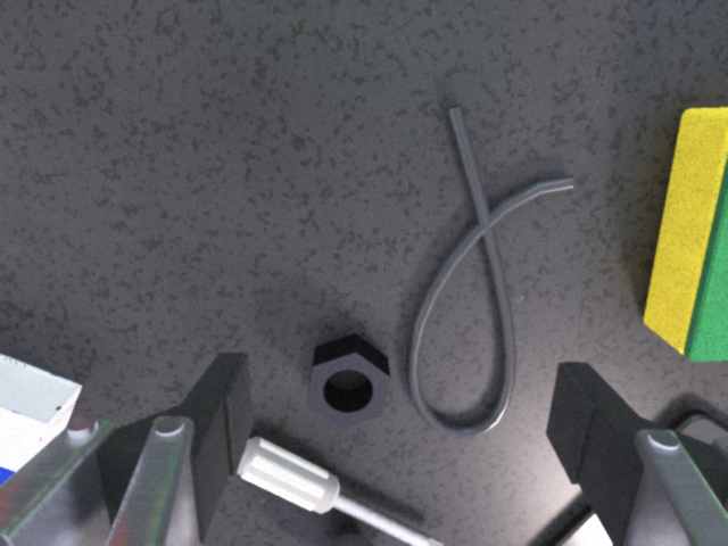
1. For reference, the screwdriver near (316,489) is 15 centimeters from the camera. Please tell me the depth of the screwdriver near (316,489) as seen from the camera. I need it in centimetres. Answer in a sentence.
The answer is 15 centimeters.
